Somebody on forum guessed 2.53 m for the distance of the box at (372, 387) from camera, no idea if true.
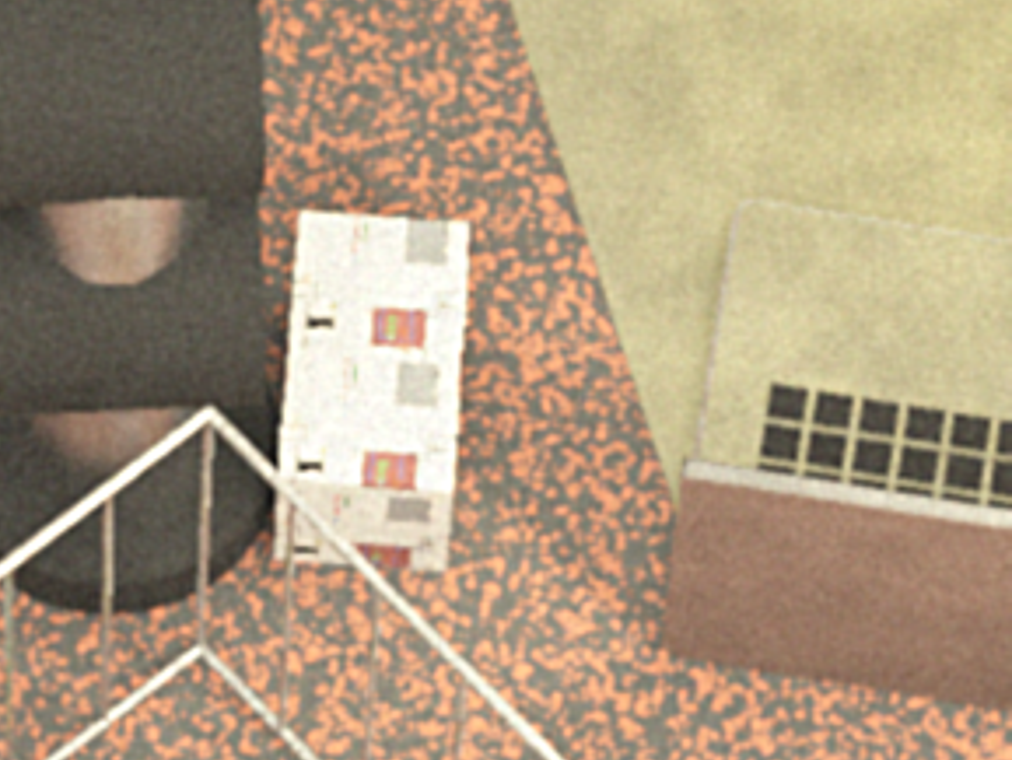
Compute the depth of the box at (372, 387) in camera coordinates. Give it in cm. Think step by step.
Real size ≈ 13.8 cm
Edge pixels: (360, 554), (384, 218)
Size in pixels = sqrt((384 - 360)^2 + (554 - 218)^2) = 337 px
Focal length ≈ 9350 px
Depth = focal length * real size / size in pixels = 9350 * 13.8 / 337 = 382.9 cm
